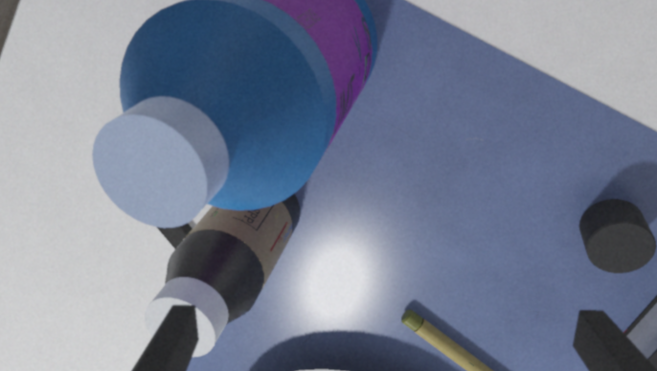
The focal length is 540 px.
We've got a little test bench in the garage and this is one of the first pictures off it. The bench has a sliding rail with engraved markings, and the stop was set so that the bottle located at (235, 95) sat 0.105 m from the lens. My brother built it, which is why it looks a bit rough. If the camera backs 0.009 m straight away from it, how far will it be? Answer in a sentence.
It works out to 0.114 m.

